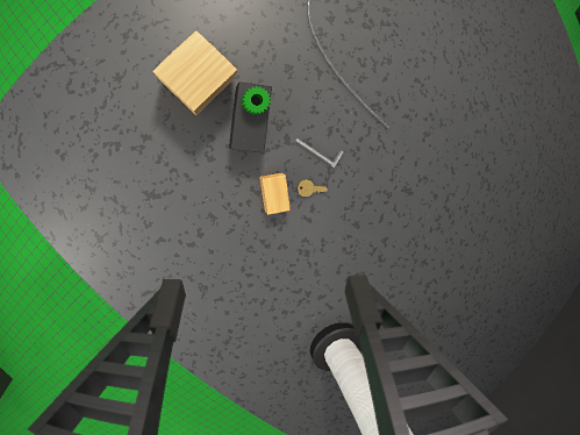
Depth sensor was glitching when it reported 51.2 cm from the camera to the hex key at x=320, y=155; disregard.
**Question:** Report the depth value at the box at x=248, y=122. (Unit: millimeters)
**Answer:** Around 336 mm.

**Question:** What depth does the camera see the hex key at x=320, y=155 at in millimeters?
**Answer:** Around 401 mm.

